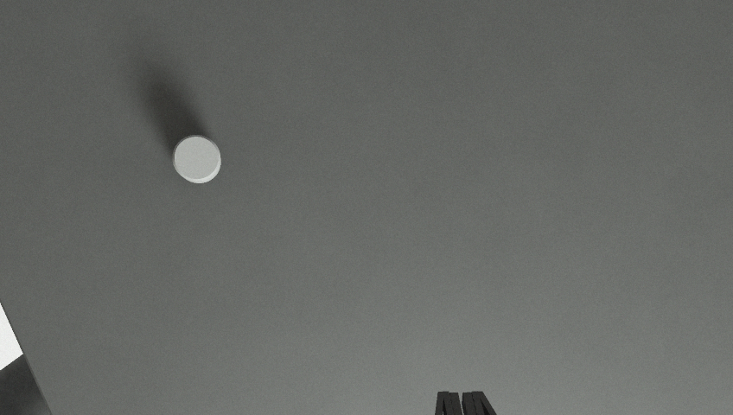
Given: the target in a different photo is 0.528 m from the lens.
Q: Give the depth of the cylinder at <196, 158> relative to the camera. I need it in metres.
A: 0.418 m
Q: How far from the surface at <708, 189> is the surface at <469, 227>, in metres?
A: 0.233 m
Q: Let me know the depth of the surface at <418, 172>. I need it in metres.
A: 0.491 m
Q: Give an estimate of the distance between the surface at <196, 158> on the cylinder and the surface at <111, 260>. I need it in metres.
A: 0.1 m
